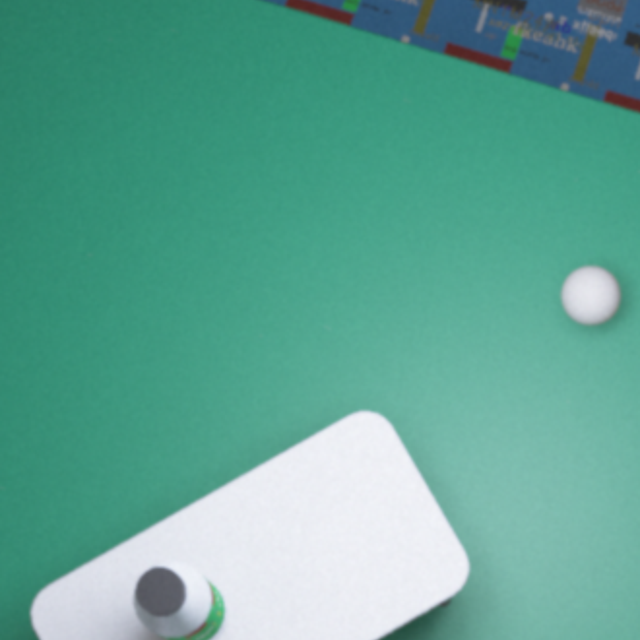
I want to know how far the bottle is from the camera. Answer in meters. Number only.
1.37
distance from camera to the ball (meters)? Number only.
1.58
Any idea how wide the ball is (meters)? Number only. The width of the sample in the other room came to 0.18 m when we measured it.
0.04
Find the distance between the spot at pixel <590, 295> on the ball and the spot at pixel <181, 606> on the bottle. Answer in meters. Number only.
0.39
